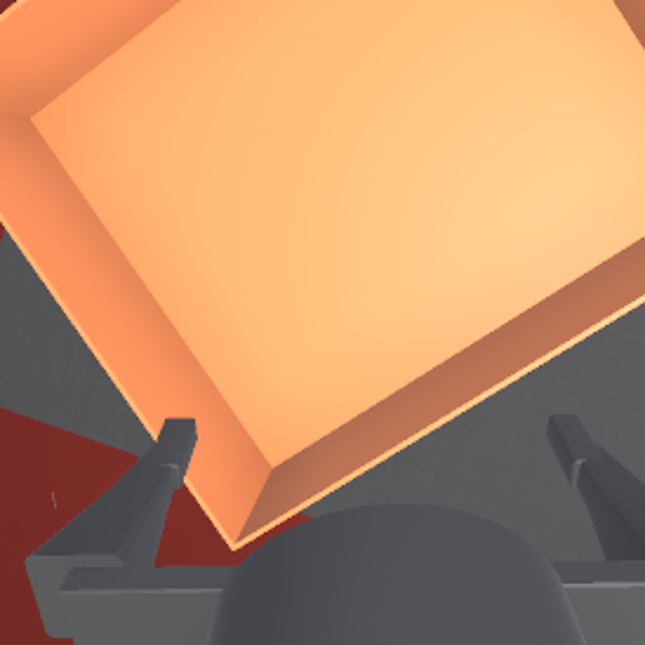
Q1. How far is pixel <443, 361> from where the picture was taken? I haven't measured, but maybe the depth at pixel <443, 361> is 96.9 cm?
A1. Somewhere near 29.3 cm.

